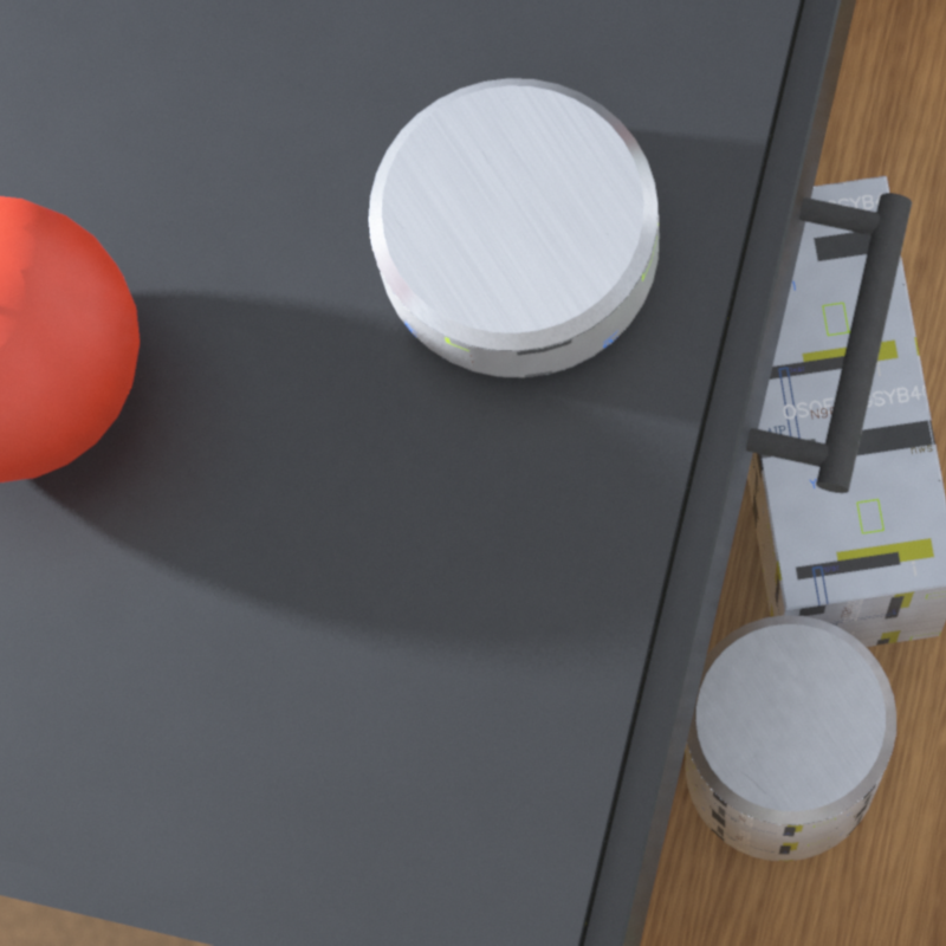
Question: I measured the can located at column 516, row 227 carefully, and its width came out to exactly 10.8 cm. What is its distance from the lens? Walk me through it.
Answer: True size ≈ 10.8 cm (your figure)
Edge pixels: (370, 227), (658, 227)
Size in pixels = 658 - 370 = 288 px
Focal length ≈ 2780 px
Depth = focal length * true size / size in pixels = 2780 * 10.8 / 288 = 104.3 cm
